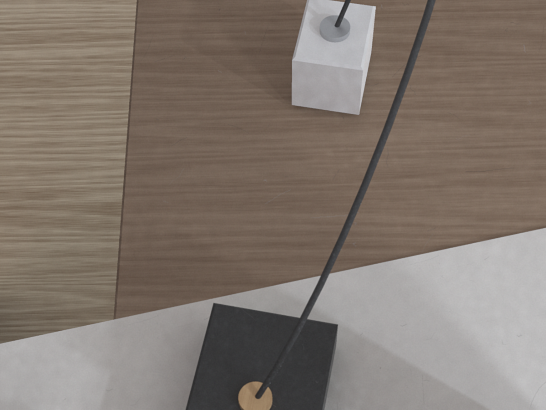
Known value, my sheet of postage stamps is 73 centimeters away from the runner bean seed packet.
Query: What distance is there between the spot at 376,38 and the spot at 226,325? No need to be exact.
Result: 31 centimeters.
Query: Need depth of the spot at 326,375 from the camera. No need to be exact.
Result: 65 centimeters.
